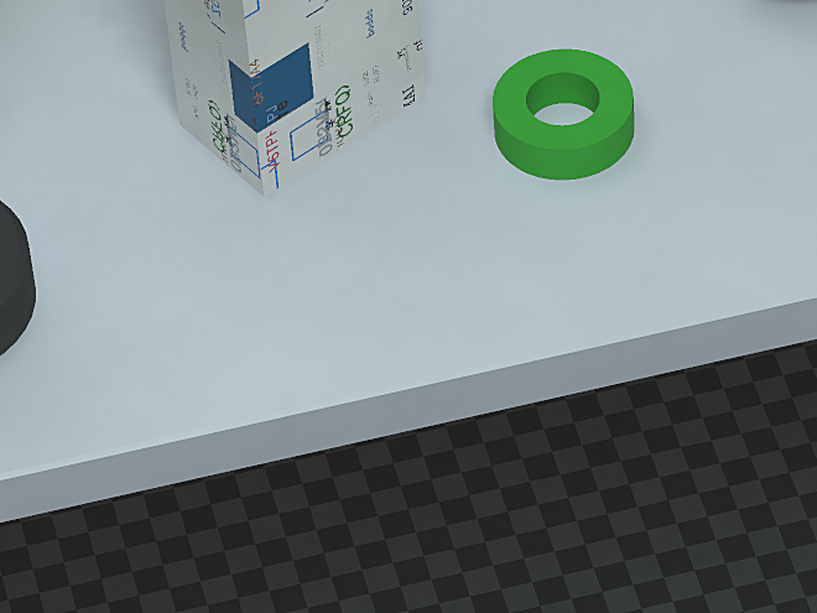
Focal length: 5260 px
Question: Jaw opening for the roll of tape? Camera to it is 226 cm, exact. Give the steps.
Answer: Depth = 226.0 cm (given)
Opposite edges: (494, 117), (633, 111)
Size in pixels = sqrt((633 - 494)^2 + (117 - 111)^2) = 139 px
Actual size = depth * size in pixels / focal length = 226.0 * 139 / 5260 = 6.0 cm
